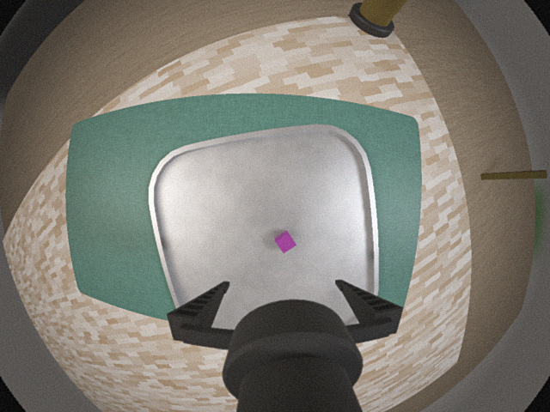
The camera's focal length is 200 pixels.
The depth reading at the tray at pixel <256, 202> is 25.1 centimeters.
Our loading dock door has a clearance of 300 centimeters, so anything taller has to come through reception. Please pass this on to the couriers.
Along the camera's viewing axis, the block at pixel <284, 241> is 23.6 centimeters out.
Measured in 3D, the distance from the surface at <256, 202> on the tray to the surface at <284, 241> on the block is 6 centimeters.
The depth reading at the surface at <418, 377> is 29.9 centimeters.
